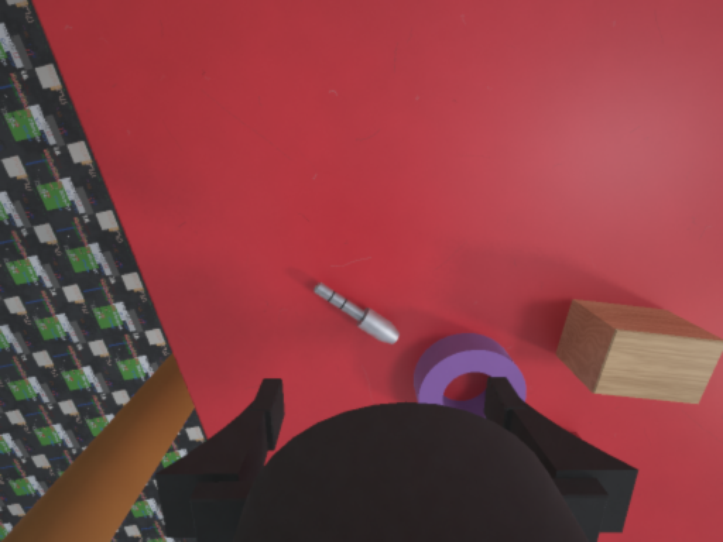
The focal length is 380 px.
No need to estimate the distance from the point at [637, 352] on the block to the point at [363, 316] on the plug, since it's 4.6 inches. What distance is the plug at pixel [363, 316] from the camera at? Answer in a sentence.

The depth of the plug at pixel [363, 316] is 7.2 inches.

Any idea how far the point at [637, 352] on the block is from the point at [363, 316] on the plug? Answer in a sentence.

Taking depth into account, the point at [637, 352] on the block and the point at [363, 316] on the plug are 4.6 inches apart.

